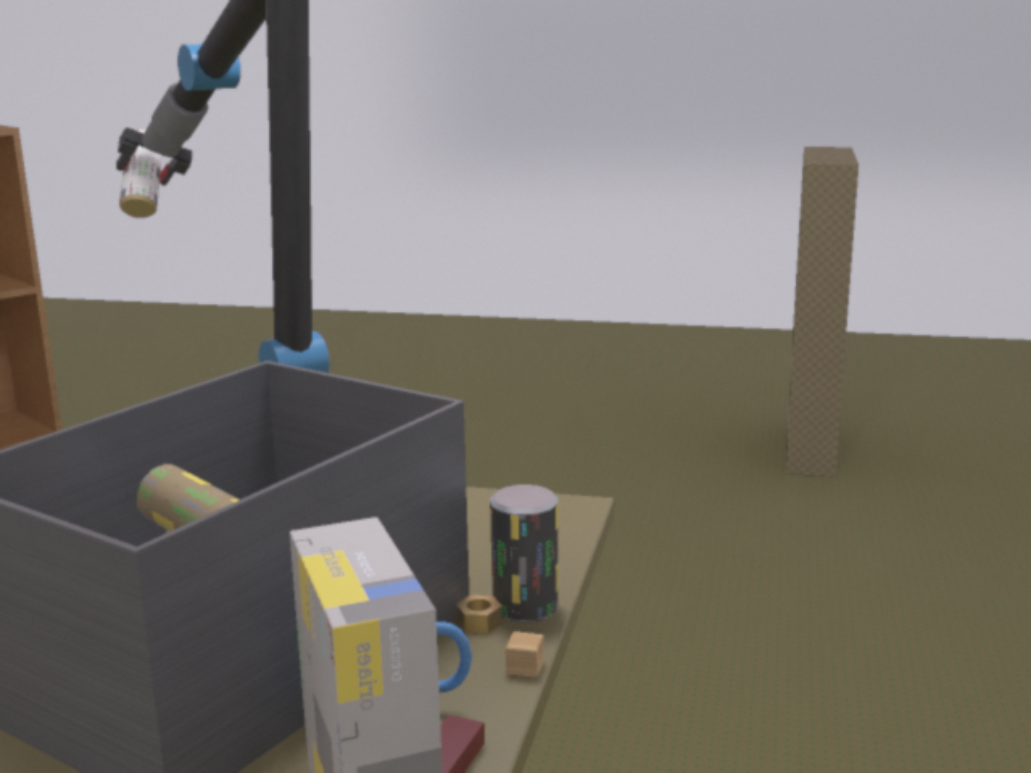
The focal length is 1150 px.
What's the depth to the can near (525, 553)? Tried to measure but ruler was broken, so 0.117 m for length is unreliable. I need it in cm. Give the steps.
Actual size ≈ 13.3 cm
Endpoints: (524, 485), (524, 622)
Size in pixels = 622 - 485 = 137 px
Distance from the camera = focal length × actual size / size in pixels = 1150 × 13.3 / 137 = 111.6 cm
